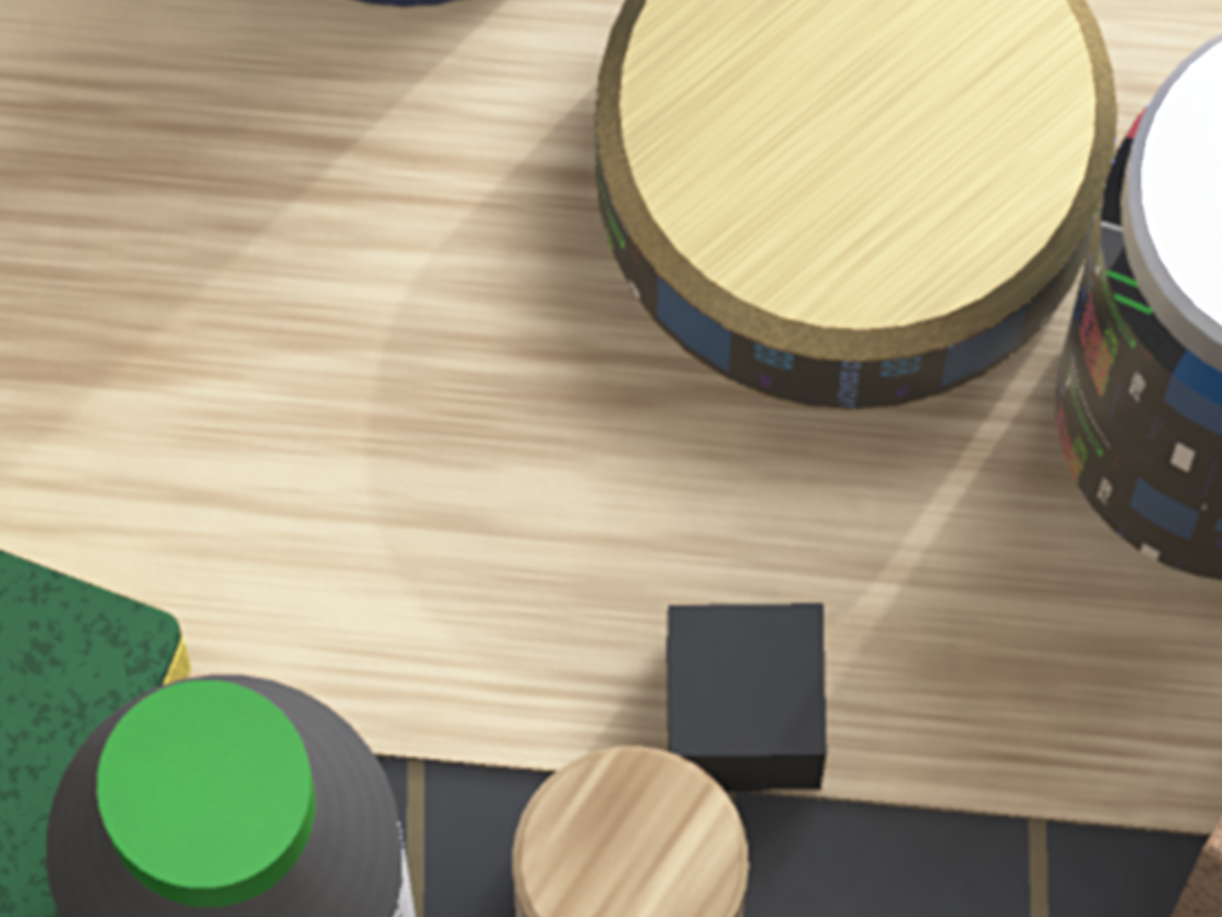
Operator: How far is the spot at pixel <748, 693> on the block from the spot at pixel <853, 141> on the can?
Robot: 9.2 cm
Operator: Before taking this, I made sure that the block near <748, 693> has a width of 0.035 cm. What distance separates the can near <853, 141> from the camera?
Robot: 89.4 cm
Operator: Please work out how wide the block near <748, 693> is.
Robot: About 2.5 cm, going by the photo. Is 0.035 cm a typo?
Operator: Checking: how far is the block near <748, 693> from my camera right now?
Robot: 88.2 cm
